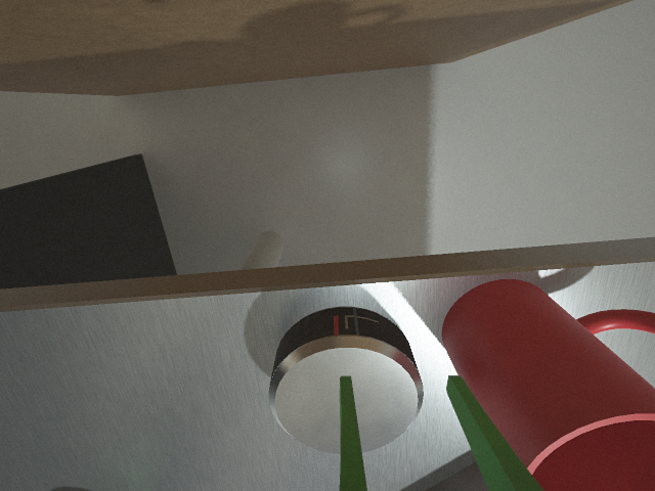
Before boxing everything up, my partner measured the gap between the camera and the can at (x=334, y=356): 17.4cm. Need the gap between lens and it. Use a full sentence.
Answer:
The distance from the camera to the can at (x=334, y=356) is 17.4cm.
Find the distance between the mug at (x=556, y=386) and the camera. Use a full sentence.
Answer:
In camera coordinates, the mug at (x=556, y=386) has a depth of 12.9cm.
